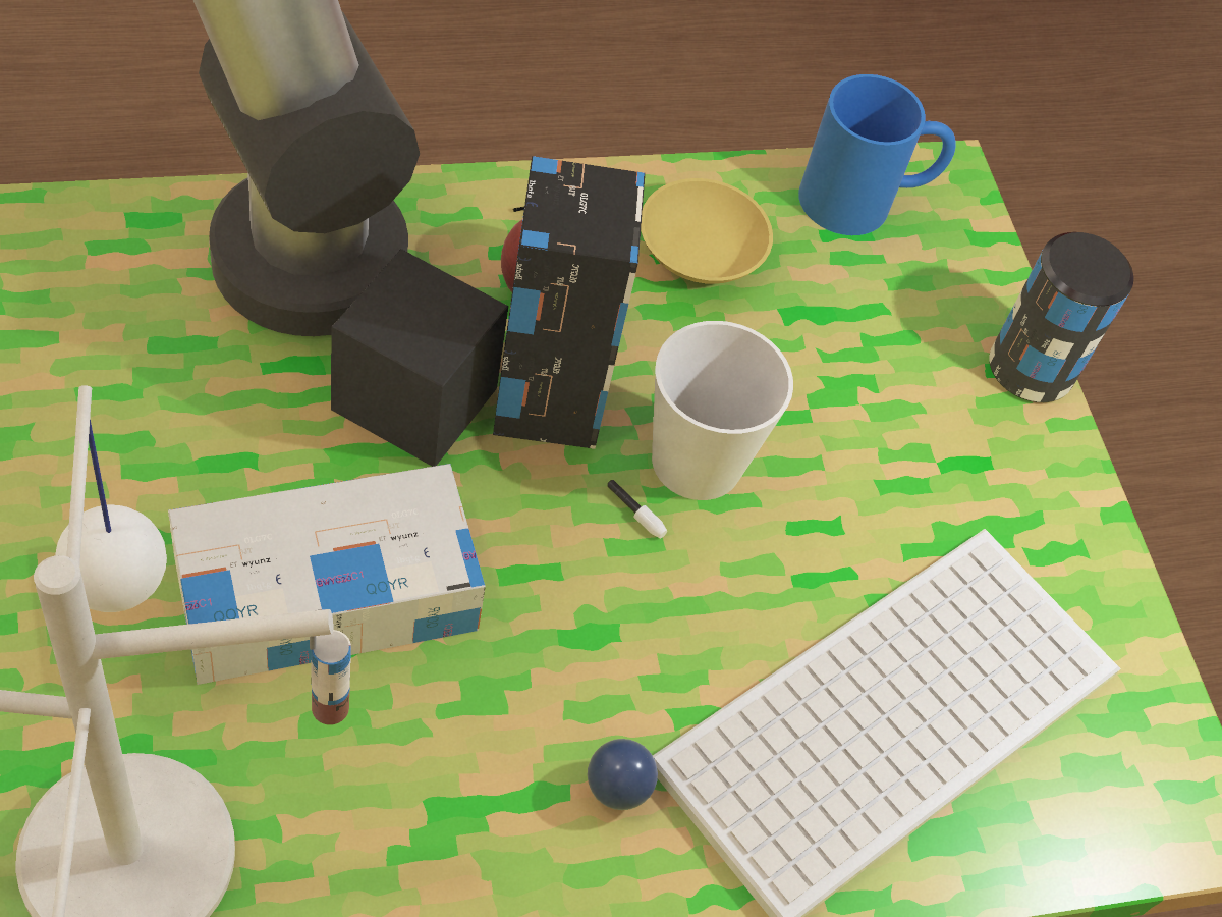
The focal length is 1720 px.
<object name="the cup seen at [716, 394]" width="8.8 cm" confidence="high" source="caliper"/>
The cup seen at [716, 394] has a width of 8.8 cm.
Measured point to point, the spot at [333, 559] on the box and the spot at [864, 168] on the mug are 50.9 cm apart.
